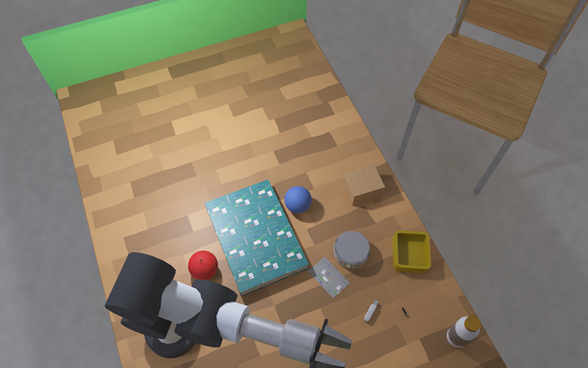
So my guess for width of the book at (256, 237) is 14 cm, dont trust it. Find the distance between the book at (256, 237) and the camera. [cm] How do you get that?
Actual size: about 16.7 cm
Edge pixels: (223, 249), (289, 223)
Size in pixels = sqrt((289 - 223)^2 + (249 - 223)^2) = 71 px
Focal length: about 520 px
Depth = focal length * actual size / size in pixels = 520 * 16.7 / 71 = 122.3 cm
